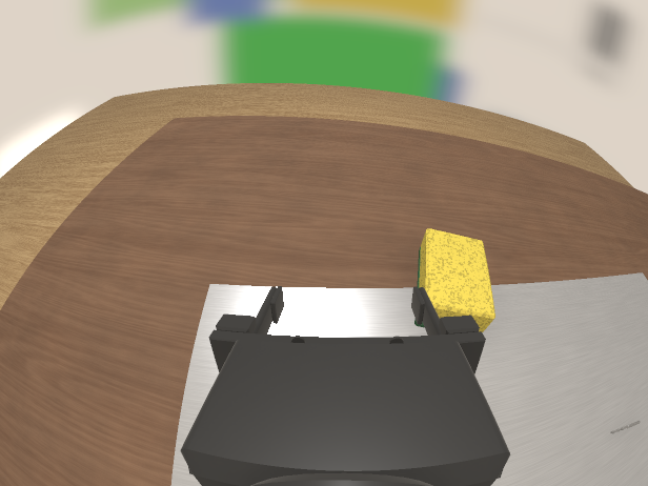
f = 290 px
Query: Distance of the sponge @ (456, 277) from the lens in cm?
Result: Around 21.2 centimeters
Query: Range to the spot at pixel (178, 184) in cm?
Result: Around 34.2 centimeters
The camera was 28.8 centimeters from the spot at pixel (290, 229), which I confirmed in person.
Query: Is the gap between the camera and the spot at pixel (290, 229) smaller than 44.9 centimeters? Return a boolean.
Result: True
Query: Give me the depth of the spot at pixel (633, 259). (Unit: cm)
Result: Around 28 centimeters
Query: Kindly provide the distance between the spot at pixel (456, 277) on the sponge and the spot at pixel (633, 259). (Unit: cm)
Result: Around 39.6 centimeters
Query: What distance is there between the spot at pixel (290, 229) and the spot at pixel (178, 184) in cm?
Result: Around 17.5 centimeters
